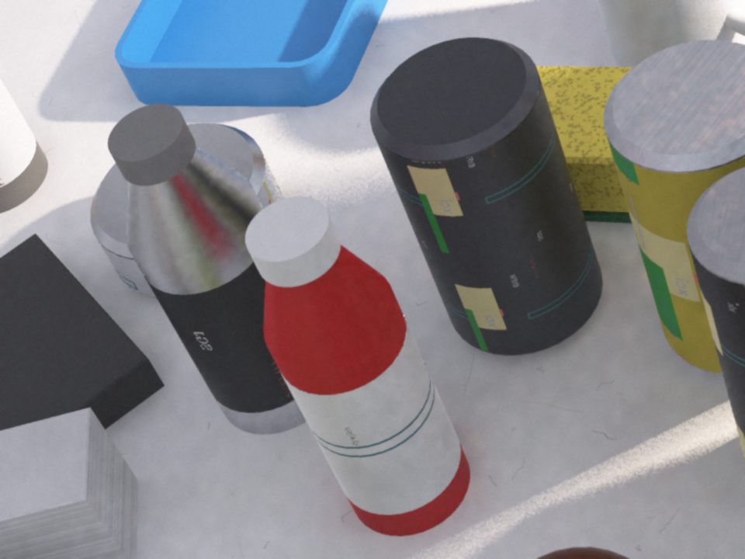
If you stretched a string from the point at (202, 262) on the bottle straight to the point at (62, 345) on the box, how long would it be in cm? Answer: ~14.3 centimetres.
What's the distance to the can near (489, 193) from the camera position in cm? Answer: ~69.6 centimetres.
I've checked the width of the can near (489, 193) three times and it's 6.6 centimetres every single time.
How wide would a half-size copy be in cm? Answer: 3.3 centimetres.
